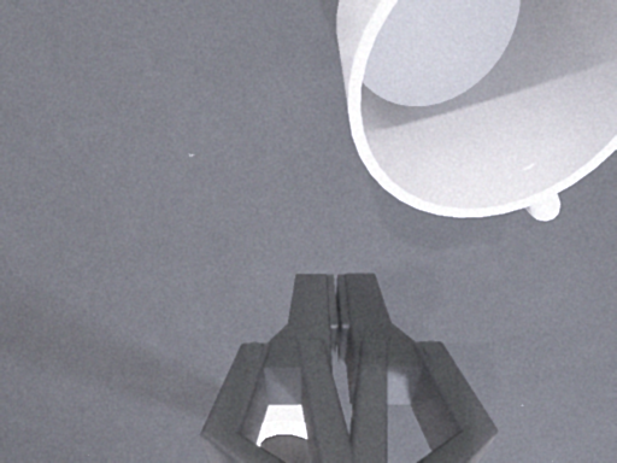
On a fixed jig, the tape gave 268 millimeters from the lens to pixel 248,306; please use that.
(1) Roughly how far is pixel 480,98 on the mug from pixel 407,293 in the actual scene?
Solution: Roughly 132 millimeters.
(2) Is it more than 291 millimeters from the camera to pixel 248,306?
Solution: No.
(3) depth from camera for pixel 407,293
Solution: Roughly 257 millimeters.
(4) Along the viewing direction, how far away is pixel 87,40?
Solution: Roughly 168 millimeters.
